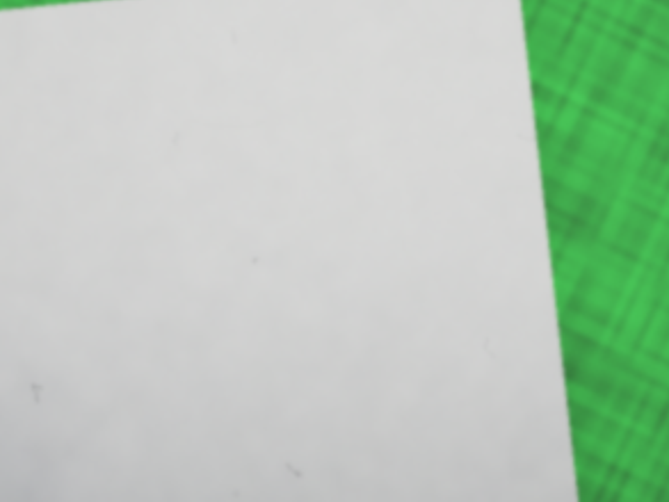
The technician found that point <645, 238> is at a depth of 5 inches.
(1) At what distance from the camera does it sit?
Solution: 5 inches
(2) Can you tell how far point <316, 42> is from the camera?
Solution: approximately 4.8 inches
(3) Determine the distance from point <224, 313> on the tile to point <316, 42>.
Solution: approximately 1.2 inches
